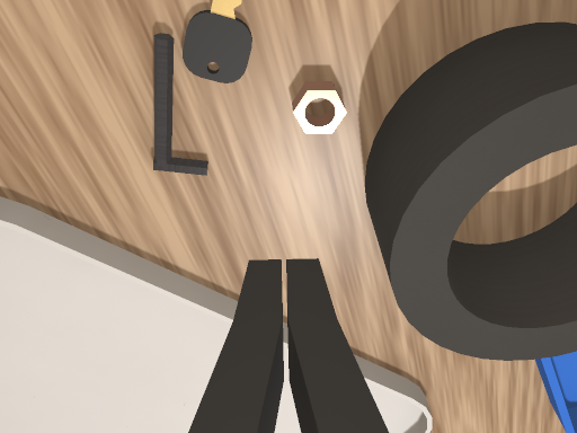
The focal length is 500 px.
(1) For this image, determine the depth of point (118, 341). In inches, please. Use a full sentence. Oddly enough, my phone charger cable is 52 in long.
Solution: Along the camera's viewing axis, point (118, 341) is 9.5 in out.
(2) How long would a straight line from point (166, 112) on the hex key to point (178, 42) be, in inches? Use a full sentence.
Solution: Between point (166, 112) on the hex key and point (178, 42), the distance is 0.9 in.
